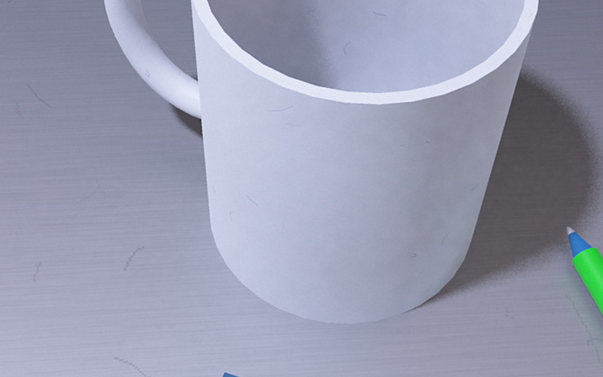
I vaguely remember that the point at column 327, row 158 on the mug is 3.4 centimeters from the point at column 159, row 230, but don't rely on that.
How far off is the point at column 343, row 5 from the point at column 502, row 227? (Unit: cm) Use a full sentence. The segment joining the point at column 502, row 227 and the point at column 343, row 5 has a length of 8.2 centimeters.
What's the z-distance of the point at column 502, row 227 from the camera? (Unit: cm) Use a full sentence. The point at column 502, row 227 is at a depth of 30.9 centimeters.
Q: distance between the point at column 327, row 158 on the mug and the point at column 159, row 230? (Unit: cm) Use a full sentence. Taking depth into account, the point at column 327, row 158 on the mug and the point at column 159, row 230 are 9.3 centimeters apart.
